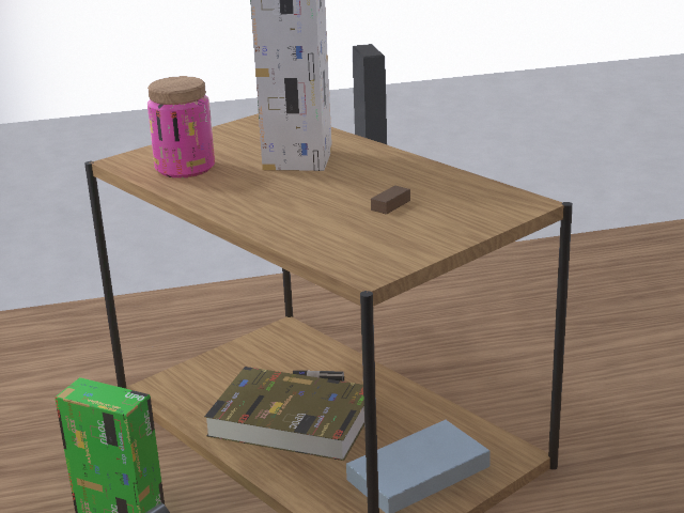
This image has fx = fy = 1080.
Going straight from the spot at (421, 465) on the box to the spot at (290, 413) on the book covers 7.1 inches.
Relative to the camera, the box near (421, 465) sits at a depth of 46.5 inches.
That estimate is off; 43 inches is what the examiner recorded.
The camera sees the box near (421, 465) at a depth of 43 inches.
